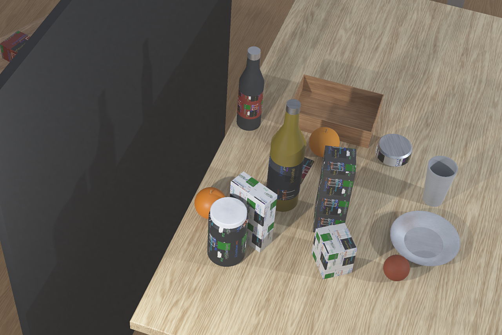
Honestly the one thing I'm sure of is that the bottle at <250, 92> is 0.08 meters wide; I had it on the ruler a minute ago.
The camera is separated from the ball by 2.59 meters.
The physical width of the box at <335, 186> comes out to 0.1 meters.
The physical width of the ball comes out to 0.08 meters.
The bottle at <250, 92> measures 0.08 meters across.
